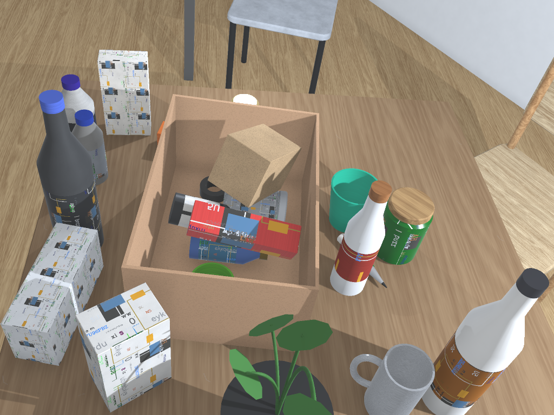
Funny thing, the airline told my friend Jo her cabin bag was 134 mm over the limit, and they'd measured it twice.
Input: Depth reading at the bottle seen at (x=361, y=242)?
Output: ~855 mm.
